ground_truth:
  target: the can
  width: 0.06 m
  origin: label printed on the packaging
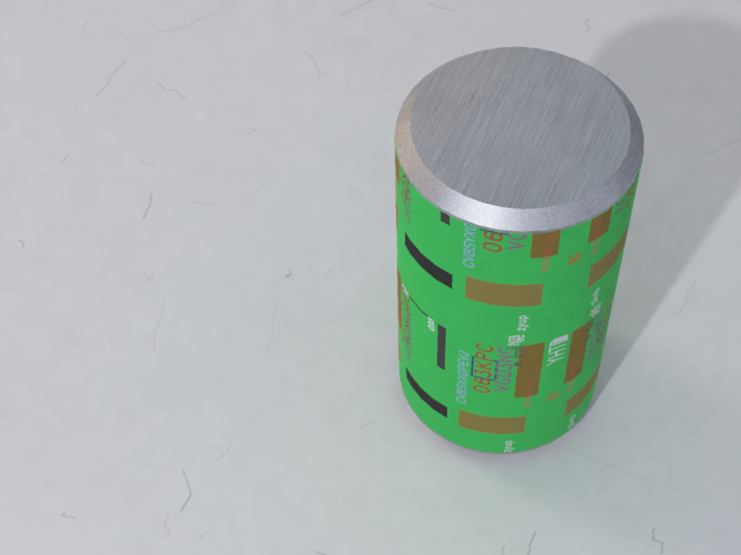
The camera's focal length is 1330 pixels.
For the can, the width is 0.06 m.
